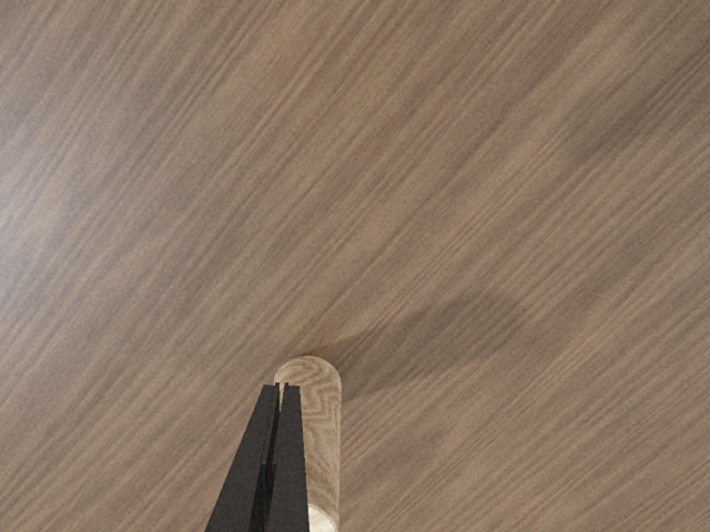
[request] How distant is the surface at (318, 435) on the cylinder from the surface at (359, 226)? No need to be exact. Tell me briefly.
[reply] The distance is about 0.06 m.
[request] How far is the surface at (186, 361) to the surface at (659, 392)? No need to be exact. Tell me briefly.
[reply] Close to 0.16 m.
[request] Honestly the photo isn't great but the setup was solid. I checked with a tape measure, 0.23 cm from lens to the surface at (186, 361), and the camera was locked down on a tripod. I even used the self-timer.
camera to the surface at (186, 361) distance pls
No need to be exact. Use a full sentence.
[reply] I think there's been a mix-up: it looks like 0.23 m, not 0.23 cm.
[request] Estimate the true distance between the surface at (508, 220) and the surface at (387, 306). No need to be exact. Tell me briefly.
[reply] About 0.05 m.
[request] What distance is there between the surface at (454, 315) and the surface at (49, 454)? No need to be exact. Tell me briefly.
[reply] My estimate is 0.15 m.
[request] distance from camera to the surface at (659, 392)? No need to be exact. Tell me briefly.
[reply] Roughly 0.23 m.
